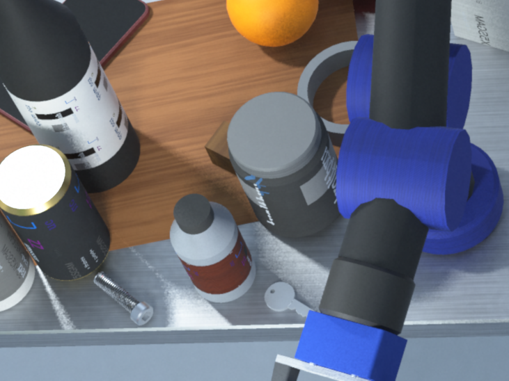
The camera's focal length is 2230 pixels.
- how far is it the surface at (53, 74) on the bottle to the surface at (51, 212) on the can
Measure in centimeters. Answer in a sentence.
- They're about 11 cm apart.
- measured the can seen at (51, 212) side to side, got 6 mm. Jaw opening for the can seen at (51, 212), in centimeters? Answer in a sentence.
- It looks closer to 6 cm, so I'd double-check that 6 mm.
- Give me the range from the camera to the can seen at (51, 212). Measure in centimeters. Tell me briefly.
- 178 cm, roughly.
